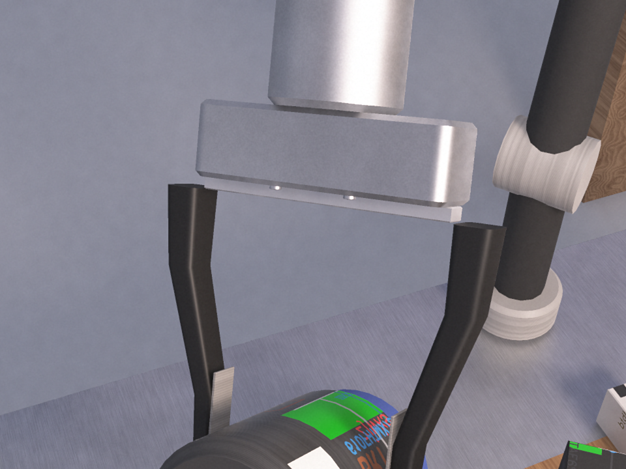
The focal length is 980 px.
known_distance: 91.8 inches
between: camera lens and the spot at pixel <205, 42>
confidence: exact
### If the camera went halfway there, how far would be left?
That would be 45.9 inches.

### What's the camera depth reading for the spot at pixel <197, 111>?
The camera is 83.8 inches from the spot at pixel <197, 111>.

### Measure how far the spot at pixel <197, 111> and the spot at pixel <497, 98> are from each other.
Straight line: 26.4 inches.

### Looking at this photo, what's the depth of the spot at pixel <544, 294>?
It's 29.4 inches away.

